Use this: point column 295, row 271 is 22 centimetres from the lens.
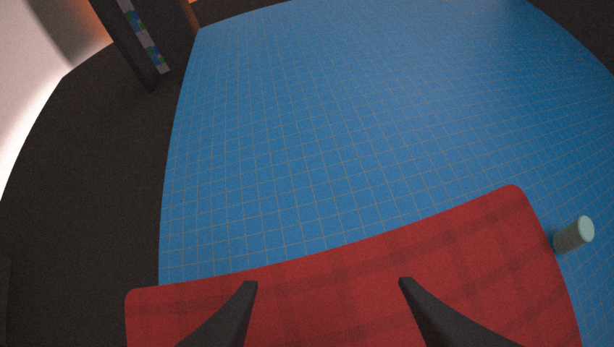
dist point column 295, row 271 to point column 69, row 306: 189.1 centimetres
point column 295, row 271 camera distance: 22 centimetres
